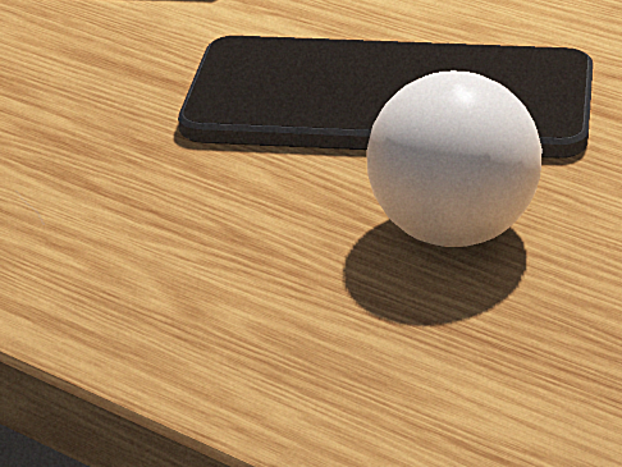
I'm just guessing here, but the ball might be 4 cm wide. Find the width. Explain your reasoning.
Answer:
Depth ≈ 64.3 cm
Endpoints: (366, 159), (540, 159)
Size in the image = 540 - 366 = 174 px
Focal length ≈ 2020 px
Actual size = depth · size in the image / focal length = 64.3 · 174 / 2020 = 5.5 cm
